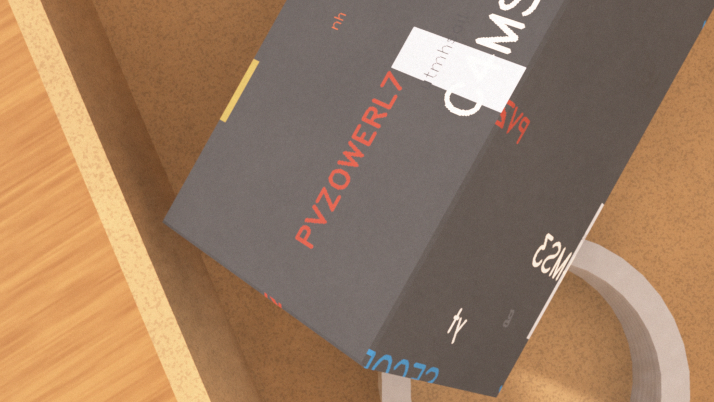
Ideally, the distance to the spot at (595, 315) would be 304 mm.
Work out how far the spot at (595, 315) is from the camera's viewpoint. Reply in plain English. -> 267 mm.
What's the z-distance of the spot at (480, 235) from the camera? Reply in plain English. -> I'd estimate 173 mm.
